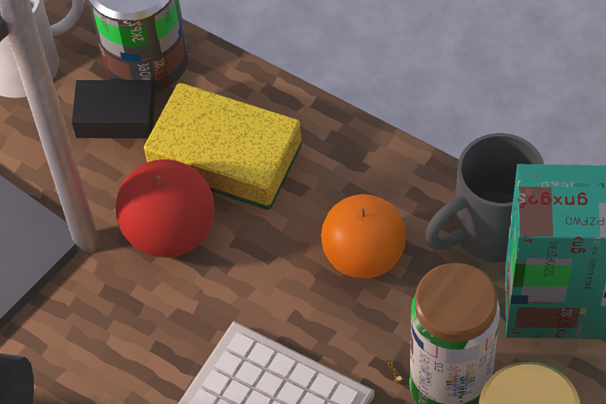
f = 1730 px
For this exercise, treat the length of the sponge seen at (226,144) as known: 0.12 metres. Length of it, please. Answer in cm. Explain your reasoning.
True size ≈ 12.0 cm (your figure)
No estimate is needed, so the answer is 12.0 cm.
